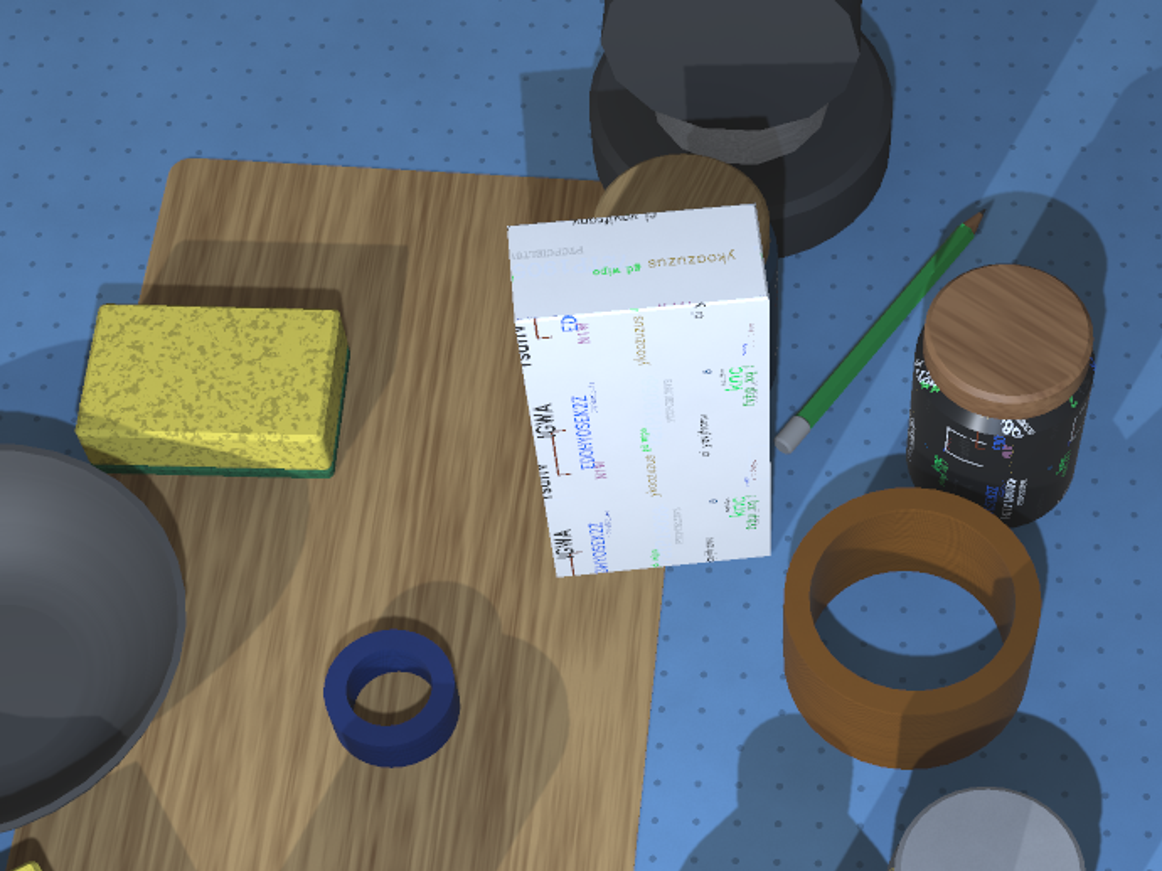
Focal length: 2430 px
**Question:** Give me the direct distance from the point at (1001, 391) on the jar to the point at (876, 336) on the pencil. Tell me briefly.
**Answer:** Roughly 5 inches.

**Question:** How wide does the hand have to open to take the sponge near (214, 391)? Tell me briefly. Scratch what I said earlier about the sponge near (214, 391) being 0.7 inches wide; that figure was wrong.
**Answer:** Close to 2.7 inches.

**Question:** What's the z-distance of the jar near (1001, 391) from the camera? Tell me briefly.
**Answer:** Depth: 34.7 inches.

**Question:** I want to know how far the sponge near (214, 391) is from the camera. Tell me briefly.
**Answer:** Its depth is about 37.5 inches.

